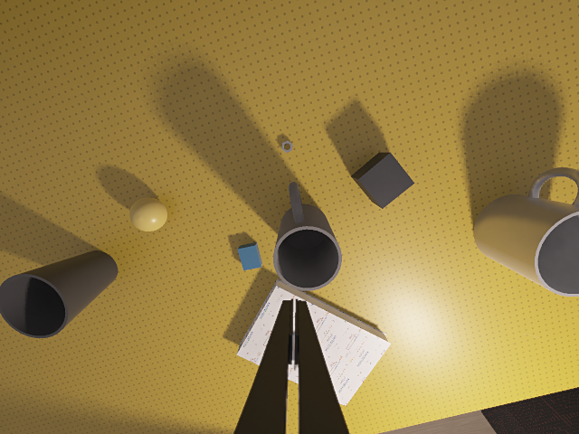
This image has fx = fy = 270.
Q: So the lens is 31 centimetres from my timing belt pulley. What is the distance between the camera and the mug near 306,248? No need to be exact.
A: around 37 centimetres
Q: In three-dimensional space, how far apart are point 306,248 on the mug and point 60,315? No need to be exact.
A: around 31 centimetres
